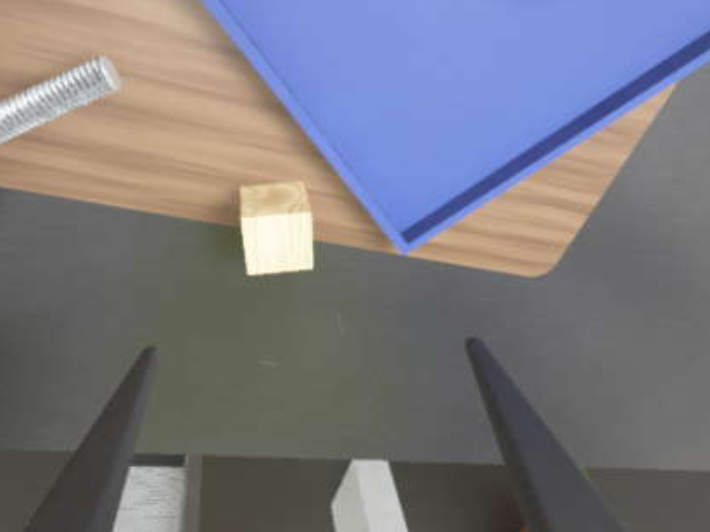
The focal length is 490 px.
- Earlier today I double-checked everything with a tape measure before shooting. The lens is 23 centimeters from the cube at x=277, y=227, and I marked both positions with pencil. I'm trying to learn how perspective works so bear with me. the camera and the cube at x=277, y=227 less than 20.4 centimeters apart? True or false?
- false
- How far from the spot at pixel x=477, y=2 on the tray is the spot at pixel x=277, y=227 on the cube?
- ~13.1 centimeters
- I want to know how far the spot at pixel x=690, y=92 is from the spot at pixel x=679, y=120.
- ~1.5 centimeters
